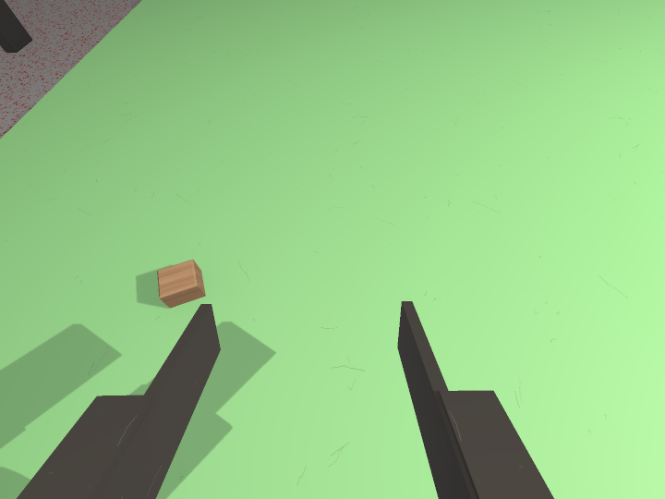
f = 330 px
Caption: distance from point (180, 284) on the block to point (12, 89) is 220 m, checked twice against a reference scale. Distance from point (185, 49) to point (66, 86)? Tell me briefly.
Around 13.6 cm, point to point.
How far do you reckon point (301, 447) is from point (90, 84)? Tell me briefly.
The distance is about 42.7 cm.
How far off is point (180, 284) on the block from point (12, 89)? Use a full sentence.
It looks closer to 217.2 cm, so I'd double-check that 220 m.
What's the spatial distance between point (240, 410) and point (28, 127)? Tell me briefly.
My estimate is 35.4 cm.
